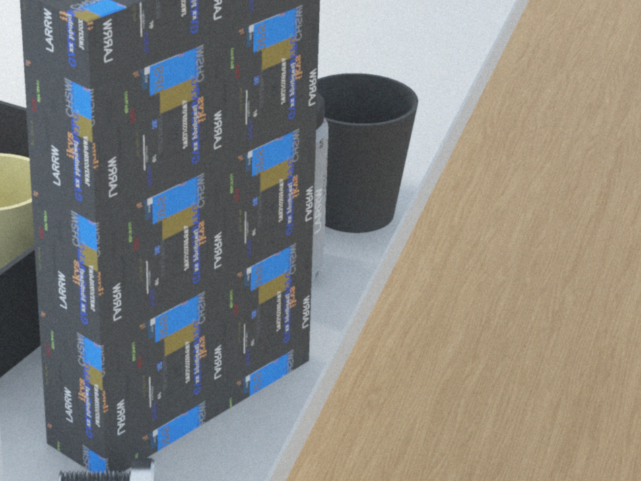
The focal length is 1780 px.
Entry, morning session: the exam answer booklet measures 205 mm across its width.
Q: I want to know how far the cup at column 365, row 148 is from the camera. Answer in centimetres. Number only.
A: 129.4
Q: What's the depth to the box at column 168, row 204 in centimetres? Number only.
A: 102.5
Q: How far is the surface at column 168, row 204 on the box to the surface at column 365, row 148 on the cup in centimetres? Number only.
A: 29.9
